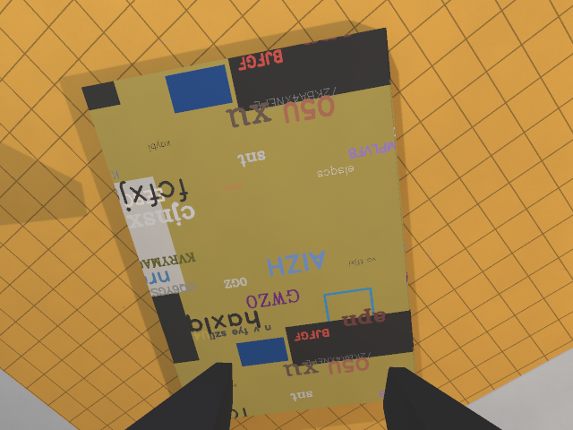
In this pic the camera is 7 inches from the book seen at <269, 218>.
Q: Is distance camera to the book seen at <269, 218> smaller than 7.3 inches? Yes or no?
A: yes
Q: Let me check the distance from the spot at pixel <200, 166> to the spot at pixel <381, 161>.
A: 3.1 inches
